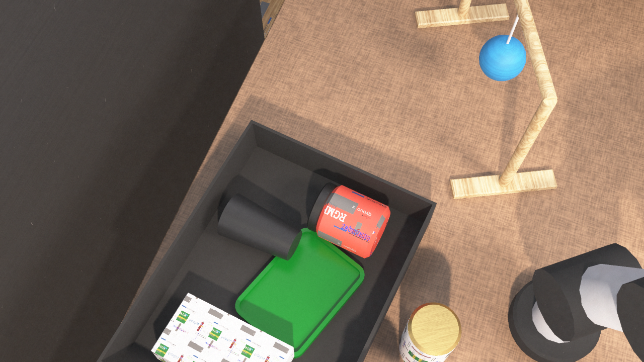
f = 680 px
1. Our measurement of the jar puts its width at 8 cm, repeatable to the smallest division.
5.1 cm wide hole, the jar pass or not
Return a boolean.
False
